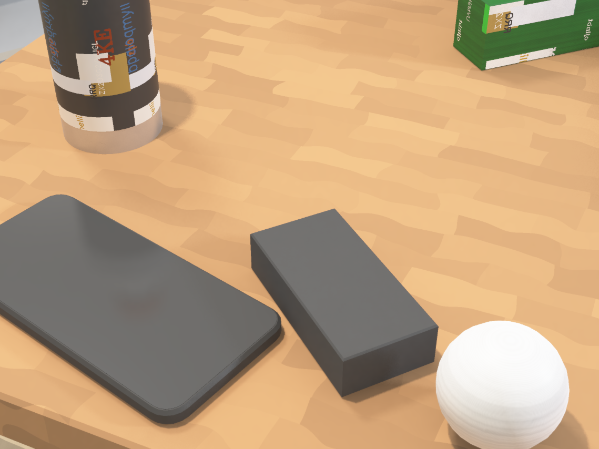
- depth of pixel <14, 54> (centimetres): 61.2
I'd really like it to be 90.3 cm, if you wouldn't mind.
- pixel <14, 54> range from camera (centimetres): 61.2
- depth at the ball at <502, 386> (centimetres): 32.1
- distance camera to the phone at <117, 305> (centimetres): 40.4
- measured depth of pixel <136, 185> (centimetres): 49.2
